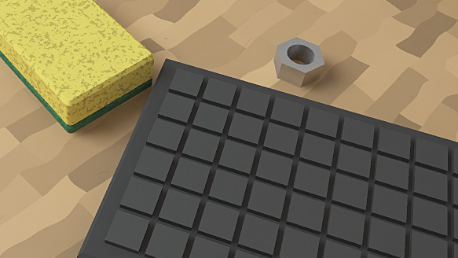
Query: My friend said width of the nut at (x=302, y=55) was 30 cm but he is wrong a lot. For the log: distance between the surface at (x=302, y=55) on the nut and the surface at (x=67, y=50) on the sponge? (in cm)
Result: 14 cm
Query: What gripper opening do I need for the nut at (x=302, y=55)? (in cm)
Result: 3 cm
